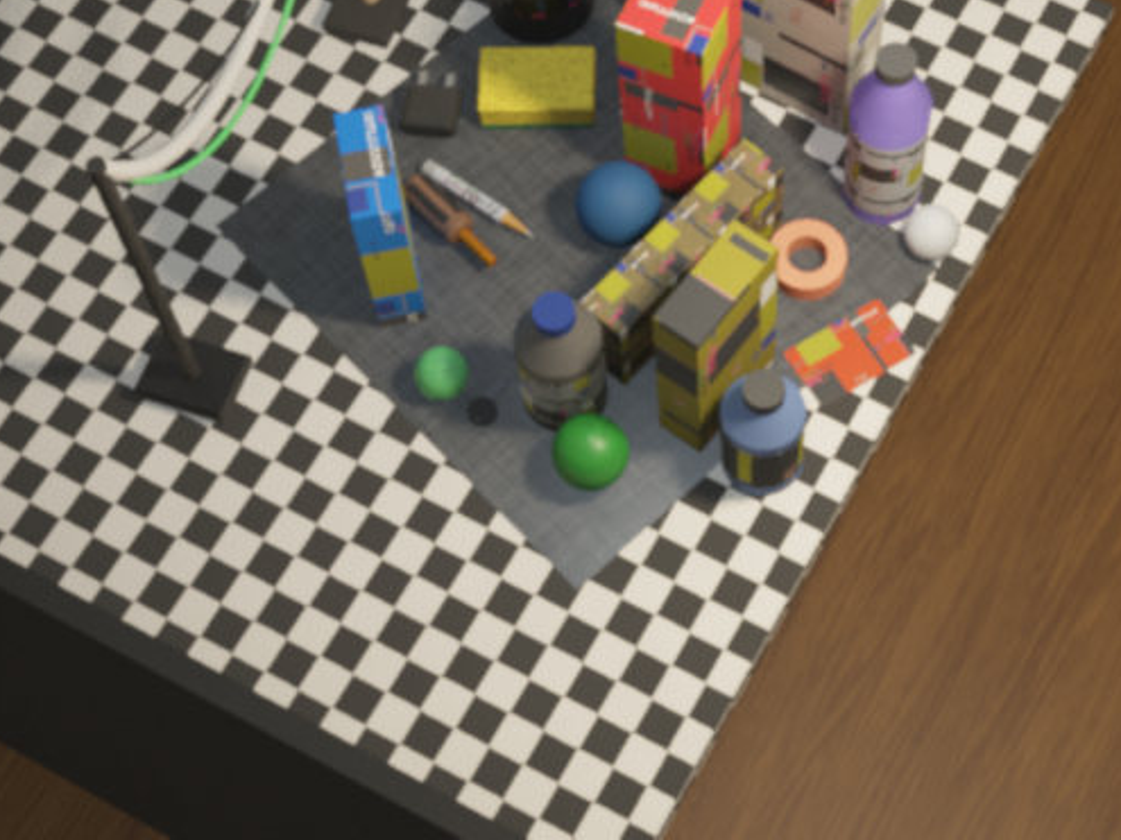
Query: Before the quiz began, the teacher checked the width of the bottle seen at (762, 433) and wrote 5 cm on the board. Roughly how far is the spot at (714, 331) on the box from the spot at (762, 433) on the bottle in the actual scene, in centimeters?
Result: 8
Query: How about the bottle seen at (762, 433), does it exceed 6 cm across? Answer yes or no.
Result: No
